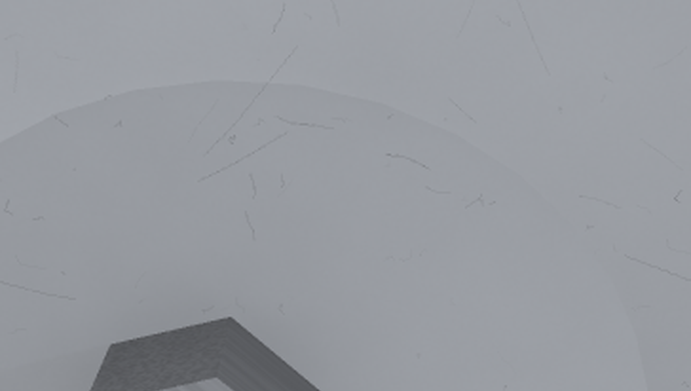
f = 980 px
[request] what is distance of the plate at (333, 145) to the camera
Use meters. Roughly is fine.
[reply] 0.16 metres or so.
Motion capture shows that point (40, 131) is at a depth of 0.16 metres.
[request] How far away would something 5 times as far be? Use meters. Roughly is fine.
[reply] It works out to 0.8 metres.
